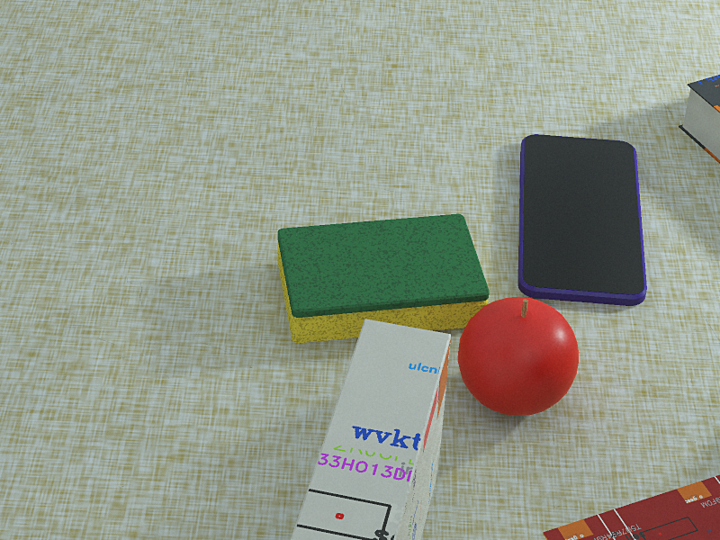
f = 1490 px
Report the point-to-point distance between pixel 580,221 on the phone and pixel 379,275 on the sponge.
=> approximately 141 mm
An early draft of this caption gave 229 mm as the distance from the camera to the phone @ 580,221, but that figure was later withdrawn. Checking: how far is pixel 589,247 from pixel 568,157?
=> approximately 86 mm
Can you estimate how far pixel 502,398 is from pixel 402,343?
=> approximately 92 mm
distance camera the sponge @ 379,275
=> approximately 812 mm
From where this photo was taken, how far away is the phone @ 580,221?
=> approximately 880 mm
